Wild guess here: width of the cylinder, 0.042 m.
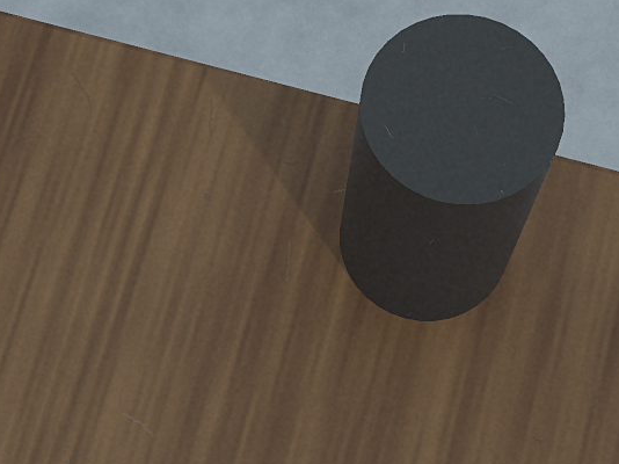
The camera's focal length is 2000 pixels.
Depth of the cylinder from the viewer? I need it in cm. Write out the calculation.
Physical size ≈ 4.1 cm
Opposite edges: (351, 152), (542, 184)
Size in pixels = √((542 - 351)² + (184 - 152)²) = 194 px
Distance = focal length × physical size / size in pixels = 2000 × 4.1 / 194 = 42.3 cm
